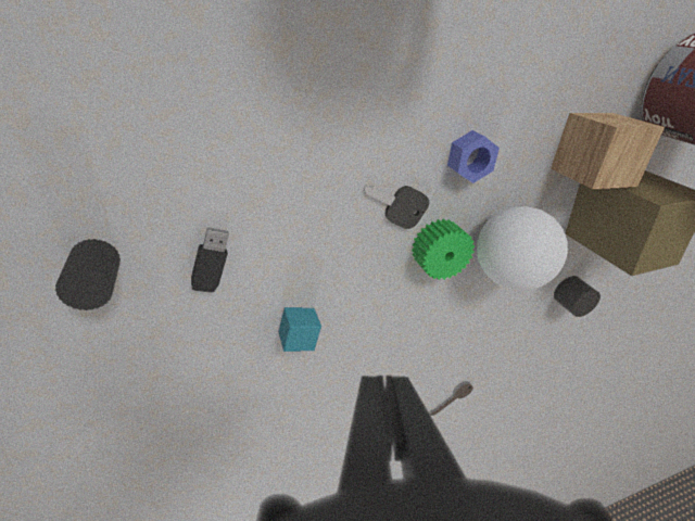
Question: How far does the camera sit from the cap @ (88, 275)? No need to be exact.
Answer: around 20 centimetres

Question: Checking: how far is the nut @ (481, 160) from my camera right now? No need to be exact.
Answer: around 27 centimetres

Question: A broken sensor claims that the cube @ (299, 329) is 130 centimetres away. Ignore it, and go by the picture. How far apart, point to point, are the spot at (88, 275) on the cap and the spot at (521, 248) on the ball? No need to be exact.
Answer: around 24 centimetres

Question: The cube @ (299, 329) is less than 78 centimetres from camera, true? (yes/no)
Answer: yes

